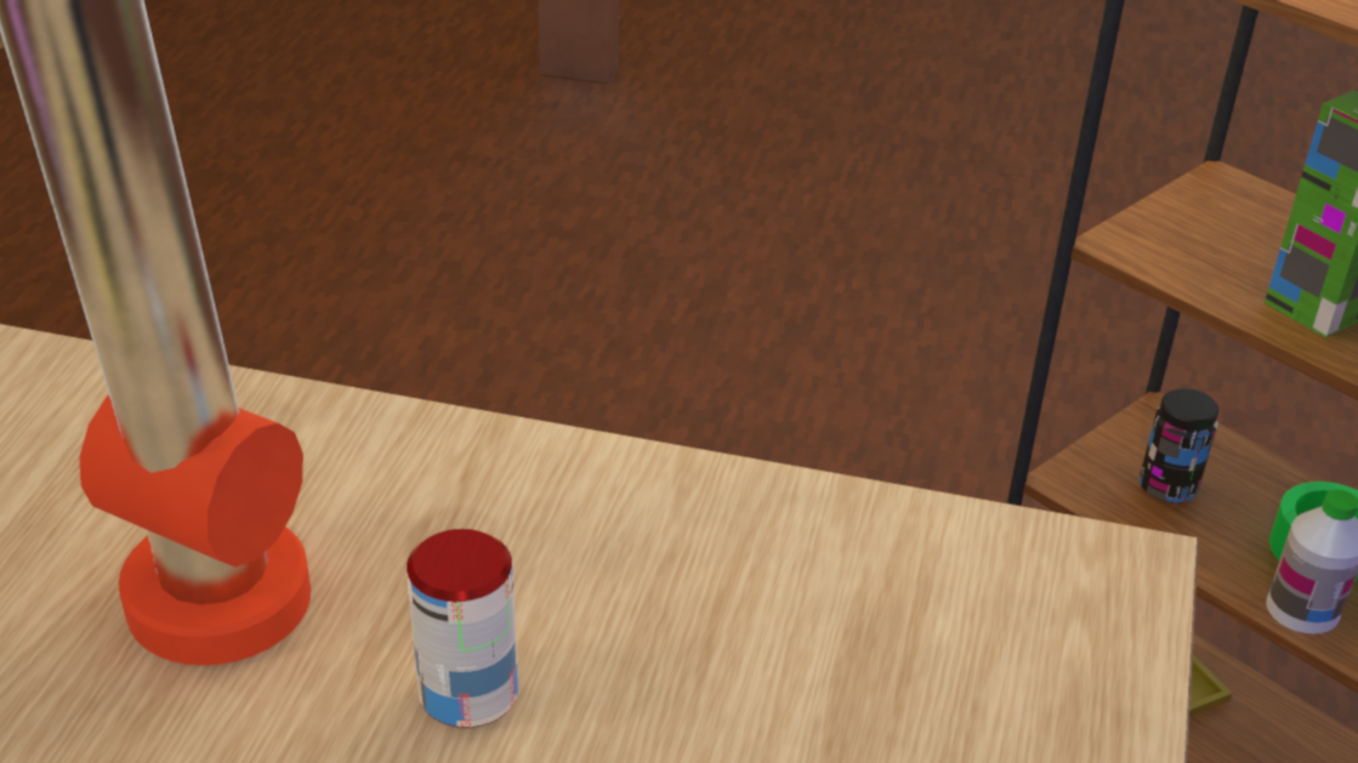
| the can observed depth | 1.086 meters. |
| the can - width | 0.064 meters. |
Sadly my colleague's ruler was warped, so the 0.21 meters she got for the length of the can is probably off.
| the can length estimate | 0.132 meters. |
